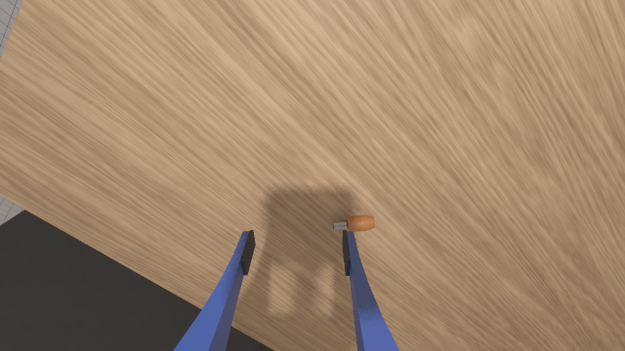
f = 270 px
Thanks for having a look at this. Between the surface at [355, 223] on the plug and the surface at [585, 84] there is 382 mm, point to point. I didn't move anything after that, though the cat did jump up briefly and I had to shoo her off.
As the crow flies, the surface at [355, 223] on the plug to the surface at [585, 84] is 382 mm.
